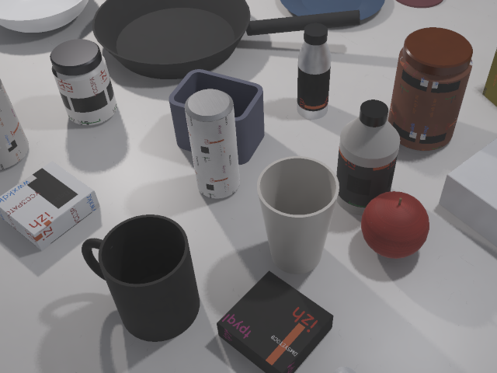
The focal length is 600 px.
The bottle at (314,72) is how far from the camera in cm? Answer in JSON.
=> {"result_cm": 77.3}
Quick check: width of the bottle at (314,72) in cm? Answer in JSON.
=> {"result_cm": 4.1}
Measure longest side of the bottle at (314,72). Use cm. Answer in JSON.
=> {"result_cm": 13.4}
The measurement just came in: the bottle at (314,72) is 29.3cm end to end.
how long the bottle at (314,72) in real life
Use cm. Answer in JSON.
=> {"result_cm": 29.3}
